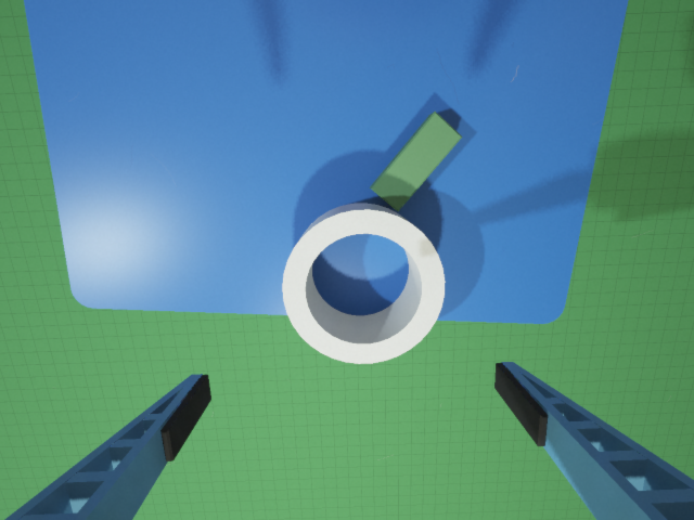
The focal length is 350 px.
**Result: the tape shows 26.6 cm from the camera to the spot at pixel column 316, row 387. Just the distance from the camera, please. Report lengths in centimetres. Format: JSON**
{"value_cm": 26.6}

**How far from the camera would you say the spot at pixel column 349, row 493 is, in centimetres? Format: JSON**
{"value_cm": 29.1}

